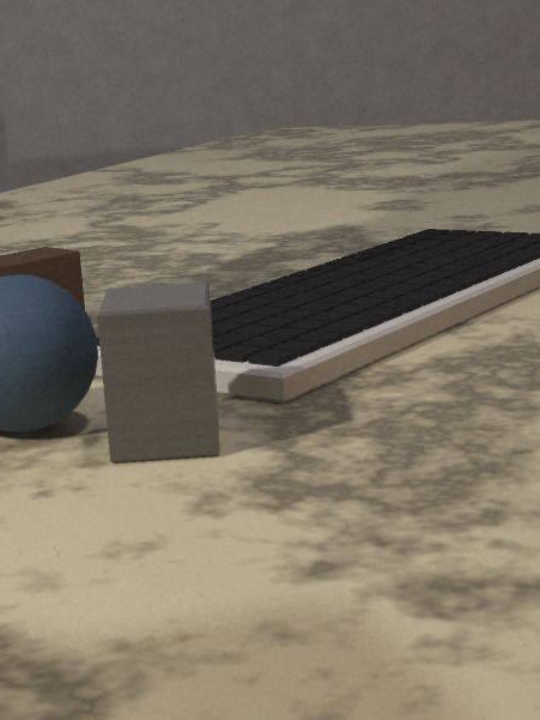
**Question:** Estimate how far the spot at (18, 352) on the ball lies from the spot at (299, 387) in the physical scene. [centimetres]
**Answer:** 13 cm

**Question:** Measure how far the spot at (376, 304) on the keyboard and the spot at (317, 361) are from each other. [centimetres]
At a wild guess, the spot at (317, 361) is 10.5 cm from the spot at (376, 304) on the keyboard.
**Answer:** 10.2 cm

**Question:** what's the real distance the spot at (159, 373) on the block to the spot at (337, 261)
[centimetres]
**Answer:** 33 cm

